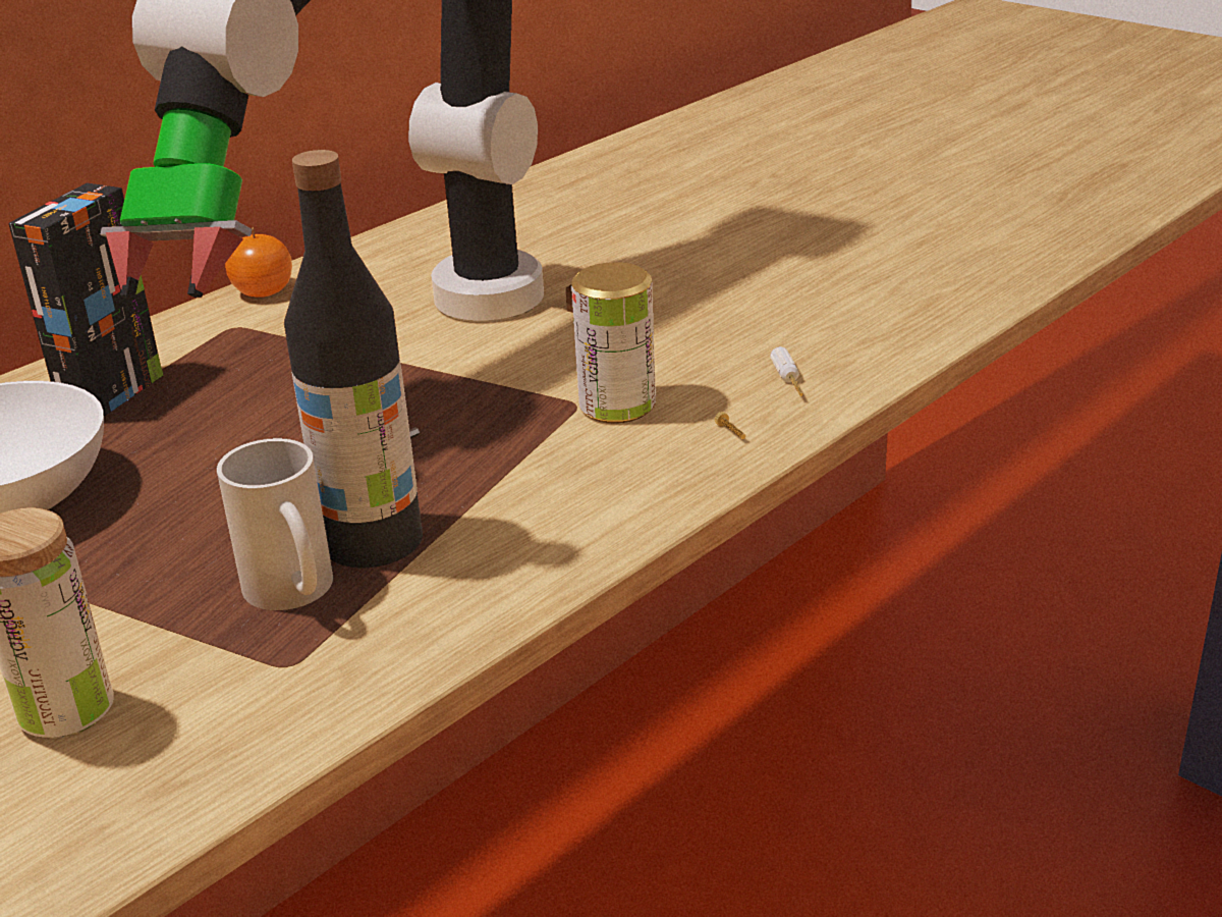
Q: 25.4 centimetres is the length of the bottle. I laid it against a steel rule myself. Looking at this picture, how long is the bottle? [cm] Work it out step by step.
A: Physical size ≈ 25.4 cm (from the question)
There's nothing to calculate: the length is 25.4 cm.
